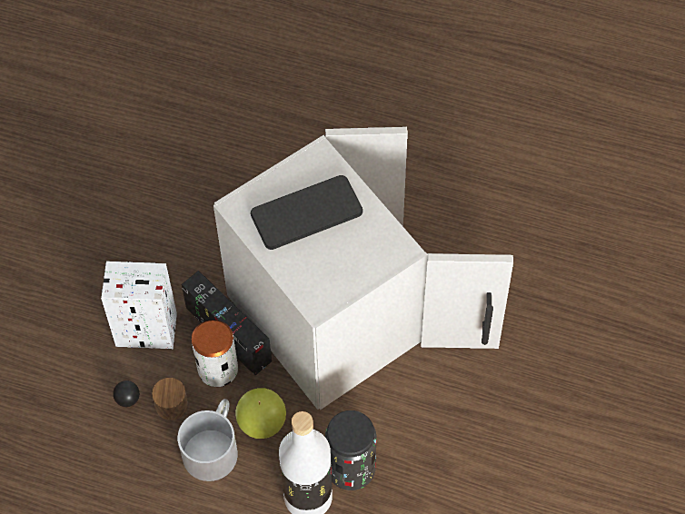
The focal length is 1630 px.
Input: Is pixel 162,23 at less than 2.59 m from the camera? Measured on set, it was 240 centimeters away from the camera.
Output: yep
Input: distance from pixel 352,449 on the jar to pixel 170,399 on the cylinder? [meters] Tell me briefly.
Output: I get 0.26 m.
